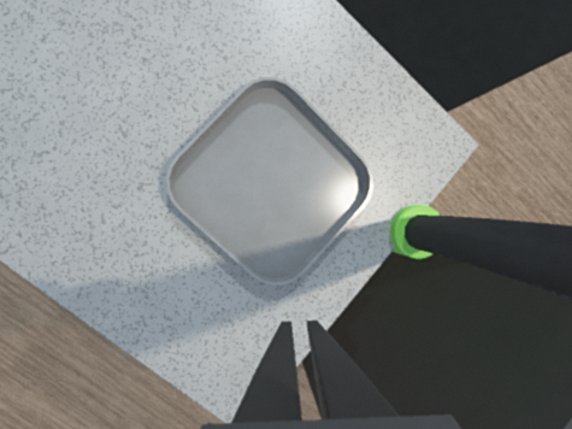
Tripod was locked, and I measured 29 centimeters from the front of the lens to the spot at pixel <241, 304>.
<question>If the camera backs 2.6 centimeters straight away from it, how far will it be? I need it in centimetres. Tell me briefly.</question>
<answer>That comes to 31.6 centimeters.</answer>
